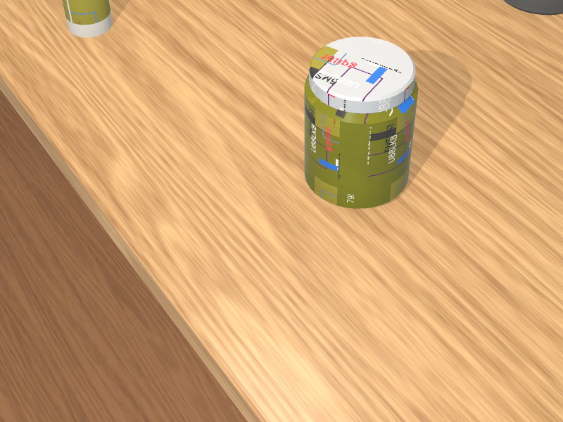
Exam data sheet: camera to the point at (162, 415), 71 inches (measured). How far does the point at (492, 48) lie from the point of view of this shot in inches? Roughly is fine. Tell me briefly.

The z-distance from the camera to the point at (492, 48) is 44 inches.

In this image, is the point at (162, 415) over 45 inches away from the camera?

Yes

